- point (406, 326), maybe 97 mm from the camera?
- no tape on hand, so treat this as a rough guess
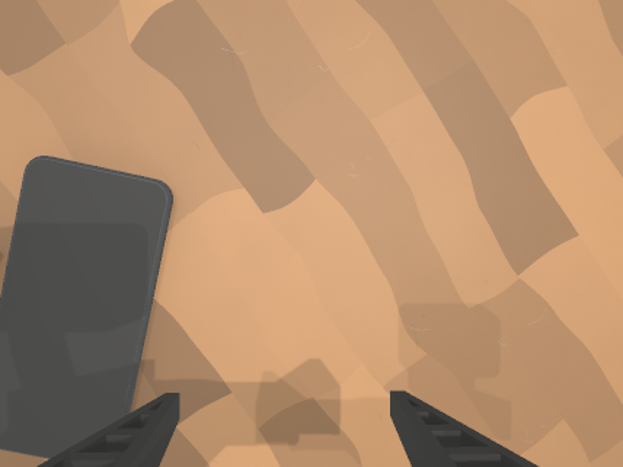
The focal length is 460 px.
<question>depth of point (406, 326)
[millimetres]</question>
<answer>254 mm</answer>
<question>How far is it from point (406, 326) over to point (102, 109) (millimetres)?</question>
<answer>200 mm</answer>
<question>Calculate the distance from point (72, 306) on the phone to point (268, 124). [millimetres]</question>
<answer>140 mm</answer>
